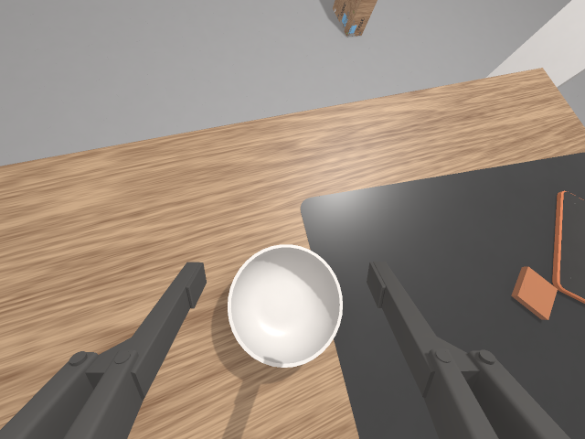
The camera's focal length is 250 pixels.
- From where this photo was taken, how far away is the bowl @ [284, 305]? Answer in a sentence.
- In camera coordinates, the bowl @ [284, 305] has a depth of 0.255 meters.
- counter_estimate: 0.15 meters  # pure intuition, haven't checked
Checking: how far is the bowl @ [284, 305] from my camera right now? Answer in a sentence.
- Along the camera's viewing axis, the bowl @ [284, 305] is 0.255 meters out.
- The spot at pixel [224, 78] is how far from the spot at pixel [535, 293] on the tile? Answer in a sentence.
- A string stretched from the spot at pixel [535, 293] on the tile to the spot at pixel [224, 78] would measure 1.402 meters.
